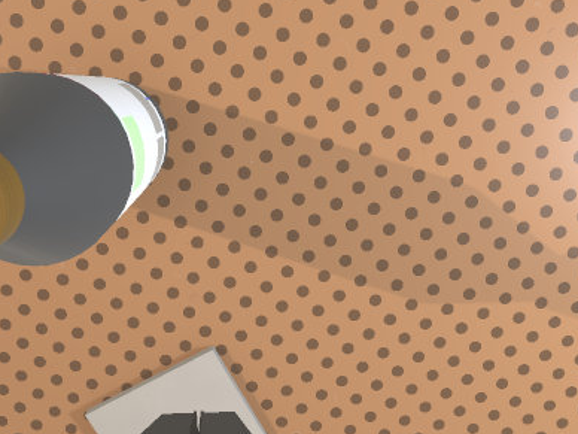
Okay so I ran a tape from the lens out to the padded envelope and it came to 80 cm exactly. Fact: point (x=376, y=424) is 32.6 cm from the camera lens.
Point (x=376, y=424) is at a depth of 32.6 cm.
